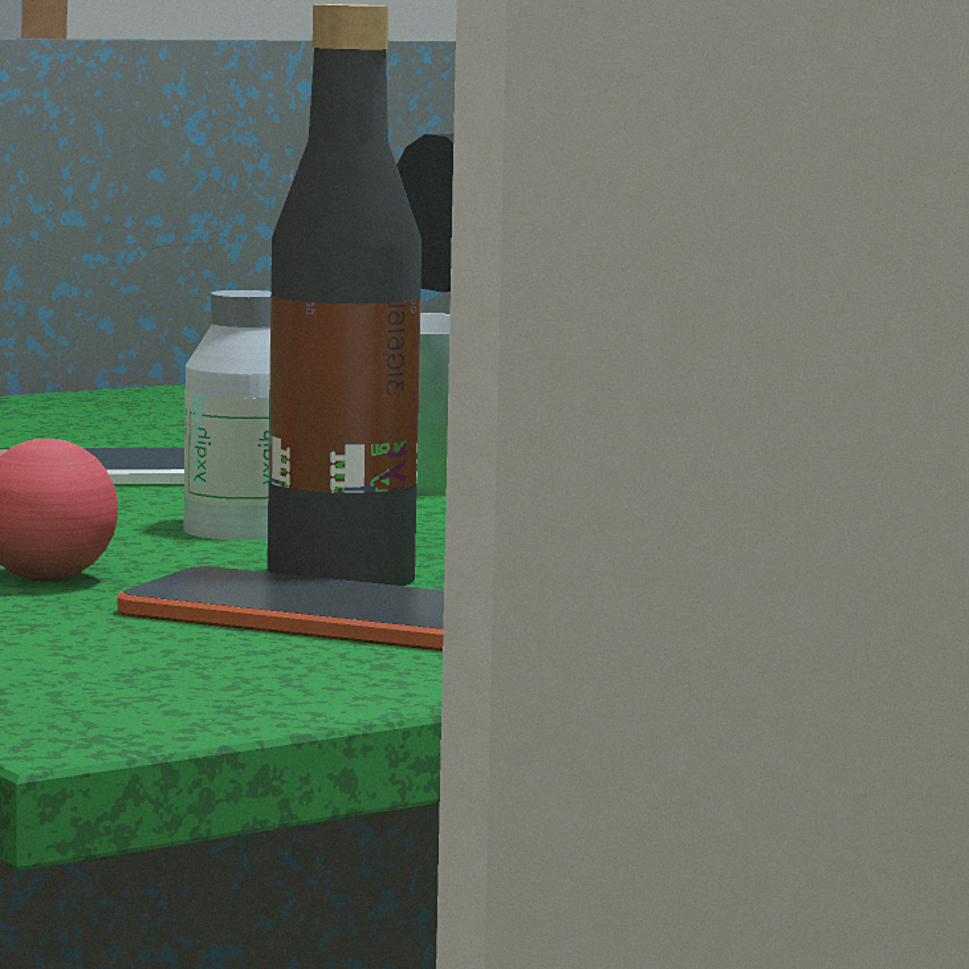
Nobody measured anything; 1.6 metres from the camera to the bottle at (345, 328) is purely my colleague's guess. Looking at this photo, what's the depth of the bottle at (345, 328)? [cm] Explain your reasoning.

Physical size ≈ 5.9 cm
Edge pixels: (271, 293), (419, 295)
Size in pixels = √((419 - 271)² + (295 - 293)²) = 148 px
Focal length ≈ 3240 px
Depth = focal length × physical size / size in pixels = 3240 × 5.9 / 148 = 129.2 cm
